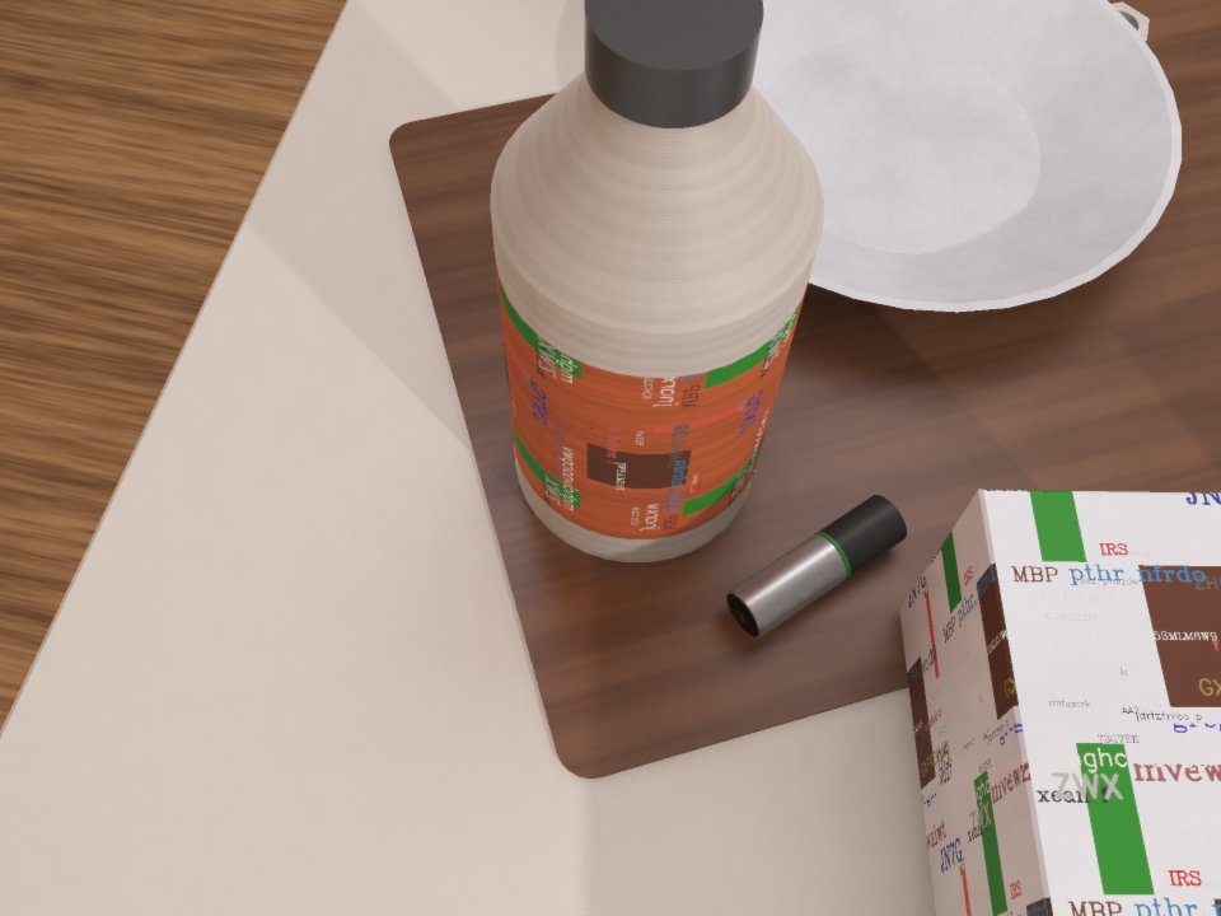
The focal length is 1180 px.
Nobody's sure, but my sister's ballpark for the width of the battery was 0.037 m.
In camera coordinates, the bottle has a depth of 0.218 m.
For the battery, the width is 0.014 m.
